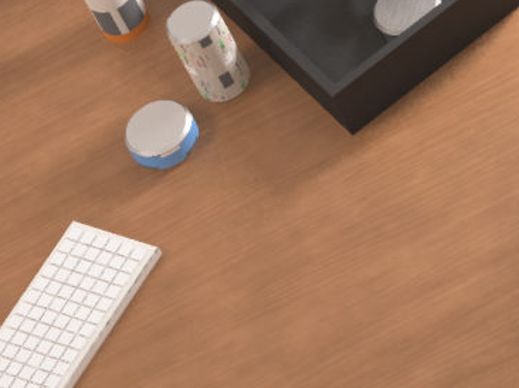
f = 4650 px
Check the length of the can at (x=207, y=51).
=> 0.13 meters
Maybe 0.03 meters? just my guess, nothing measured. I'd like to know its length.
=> 0.13 meters
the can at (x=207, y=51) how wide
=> 0.06 meters
